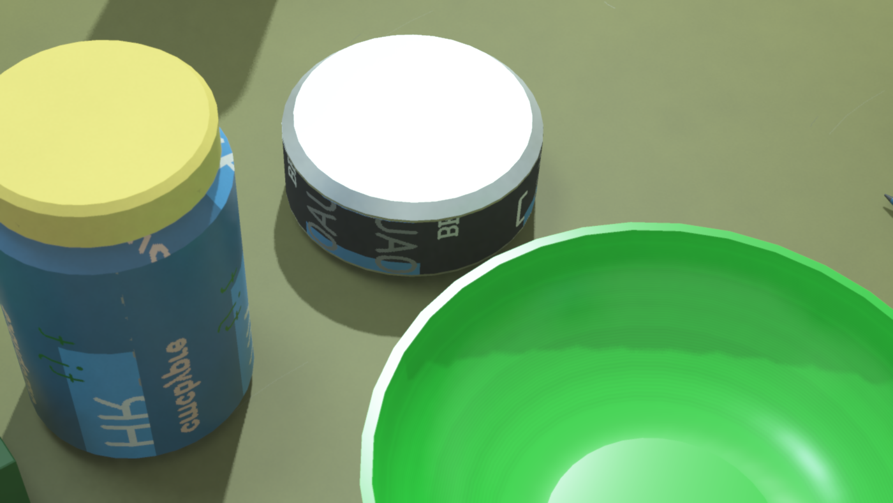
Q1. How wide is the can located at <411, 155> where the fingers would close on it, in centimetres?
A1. 8.2 cm

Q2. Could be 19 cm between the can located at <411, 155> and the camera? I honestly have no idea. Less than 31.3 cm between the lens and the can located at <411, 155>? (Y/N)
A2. N

